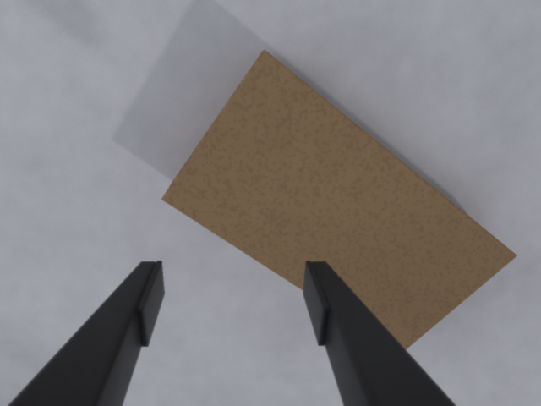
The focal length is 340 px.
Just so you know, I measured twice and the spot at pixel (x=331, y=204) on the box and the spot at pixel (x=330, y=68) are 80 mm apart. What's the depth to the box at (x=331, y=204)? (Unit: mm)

Along the camera's viewing axis, the box at (x=331, y=204) is 199 mm out.

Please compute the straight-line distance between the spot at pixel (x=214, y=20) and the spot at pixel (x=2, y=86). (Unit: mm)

A string stretched from the spot at pixel (x=214, y=20) to the spot at pixel (x=2, y=86) would measure 133 mm.

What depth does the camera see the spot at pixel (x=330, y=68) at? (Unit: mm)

The spot at pixel (x=330, y=68) has a depth from the camera of 204 mm.

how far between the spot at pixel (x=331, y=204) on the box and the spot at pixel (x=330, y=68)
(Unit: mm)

Going straight from the spot at pixel (x=331, y=204) on the box to the spot at pixel (x=330, y=68) covers 80 mm.

